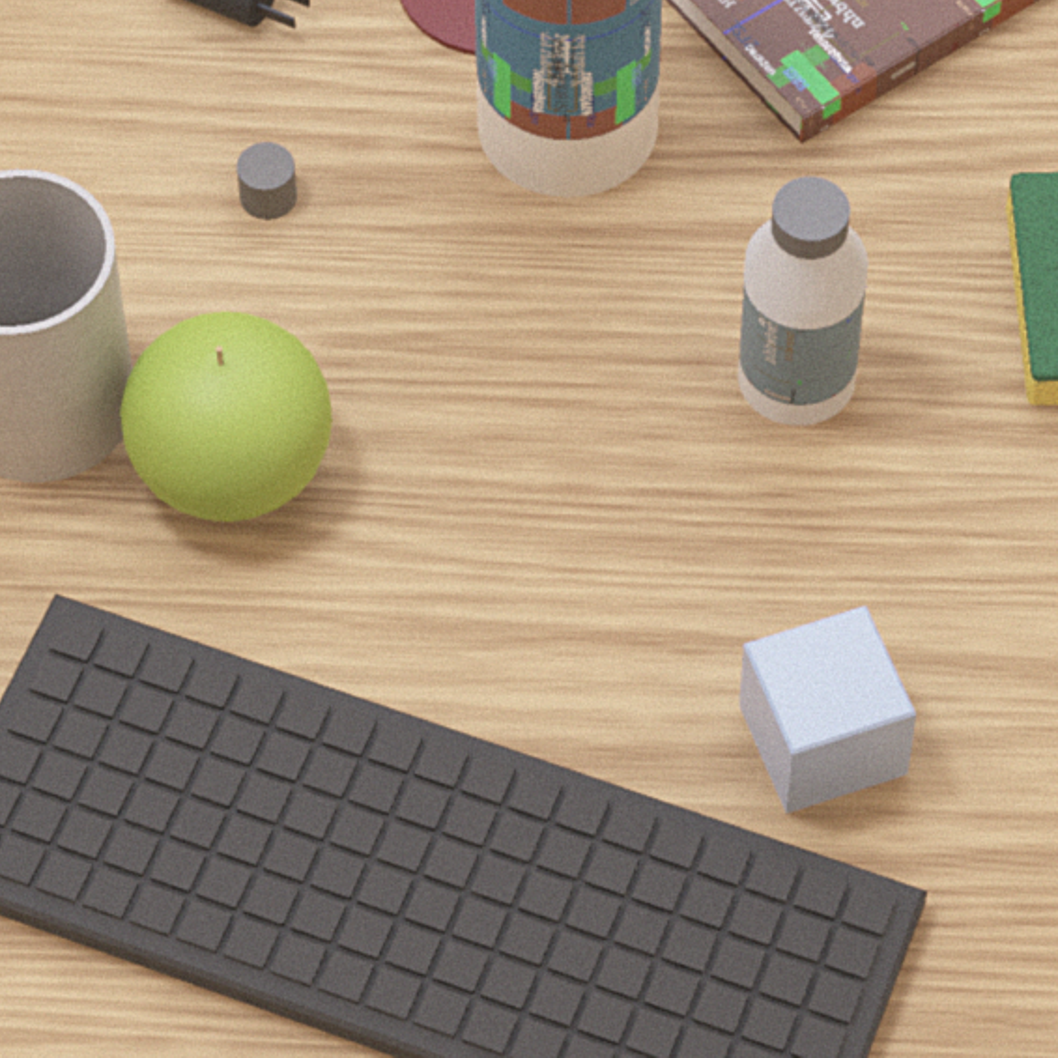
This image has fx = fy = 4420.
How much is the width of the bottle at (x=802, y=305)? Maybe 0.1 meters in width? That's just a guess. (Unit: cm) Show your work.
Distance ≈ 172.5 cm
Edge pixels: (742, 294), (863, 306)
Apparent size = sqrt((863 - 742)^2 + (306 - 294)^2) = 122 px
True size = distance * apparent size / focal length = 172.5 * 122 / 4420 = 4.8 cm
